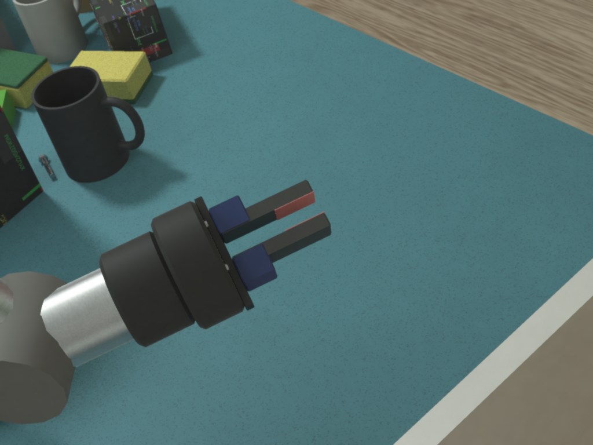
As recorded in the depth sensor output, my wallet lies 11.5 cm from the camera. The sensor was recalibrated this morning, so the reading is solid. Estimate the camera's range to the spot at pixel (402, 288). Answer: 83.7 cm.
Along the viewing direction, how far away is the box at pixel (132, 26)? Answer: 113.1 cm.
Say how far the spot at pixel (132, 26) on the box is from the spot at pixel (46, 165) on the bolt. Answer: 20.3 cm.
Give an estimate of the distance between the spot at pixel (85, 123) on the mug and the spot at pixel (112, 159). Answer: 5.6 cm.
